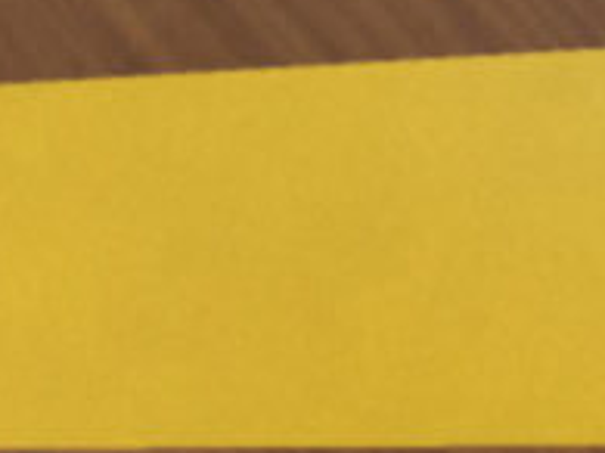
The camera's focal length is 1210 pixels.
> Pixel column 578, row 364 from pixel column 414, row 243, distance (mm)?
About 32 millimetres
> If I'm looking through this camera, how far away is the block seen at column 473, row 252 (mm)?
About 194 millimetres
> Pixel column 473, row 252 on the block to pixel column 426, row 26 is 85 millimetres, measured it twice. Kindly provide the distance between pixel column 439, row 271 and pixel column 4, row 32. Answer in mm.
About 137 millimetres
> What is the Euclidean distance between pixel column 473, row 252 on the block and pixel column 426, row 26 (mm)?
85 millimetres
